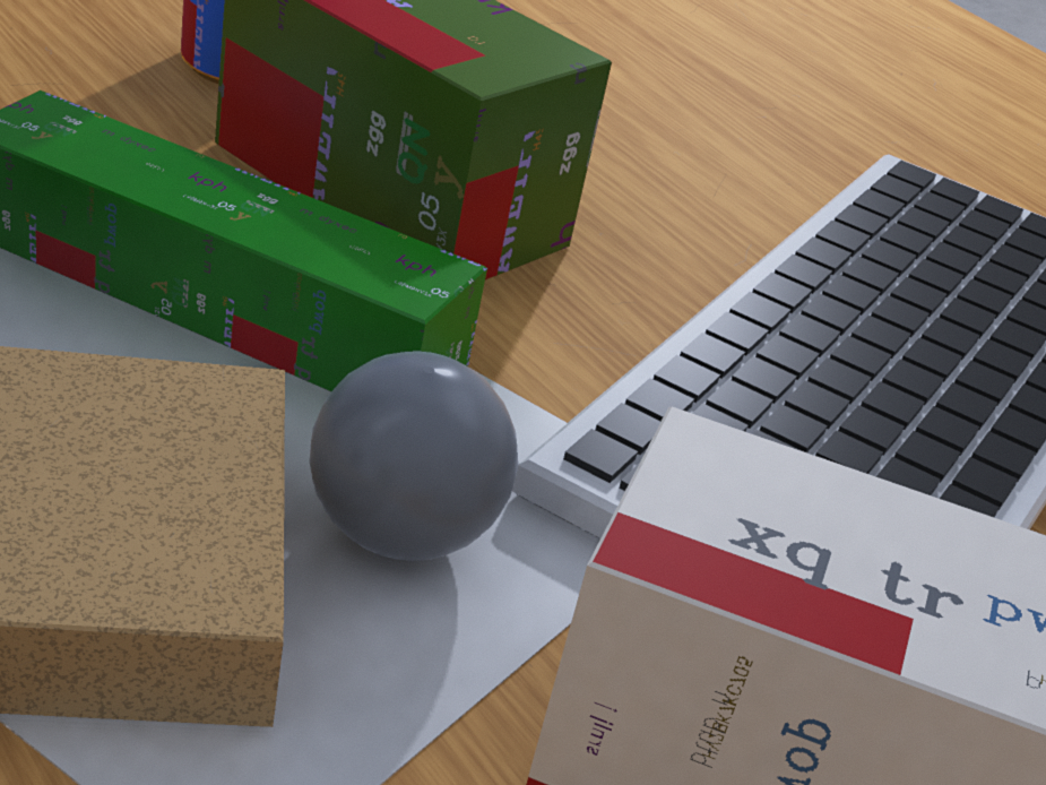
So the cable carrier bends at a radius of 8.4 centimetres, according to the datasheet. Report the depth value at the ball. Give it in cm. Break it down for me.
Real size ~ 5.5 cm
Edge pixels: (310, 456), (517, 456)
Apparent size = 517 - 310 = 207 px
Focal length ~ 1590 px
Depth = focal length * real size / apparent size = 1590 * 5.5 / 207 = 42.2 cm
